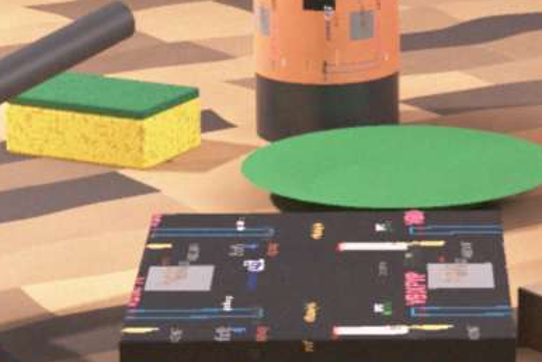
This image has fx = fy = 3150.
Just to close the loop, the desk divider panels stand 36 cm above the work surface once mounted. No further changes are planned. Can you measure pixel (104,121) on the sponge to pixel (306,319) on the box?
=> 50 cm
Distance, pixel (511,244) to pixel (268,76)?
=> 26 cm
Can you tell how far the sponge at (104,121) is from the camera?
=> 185 cm
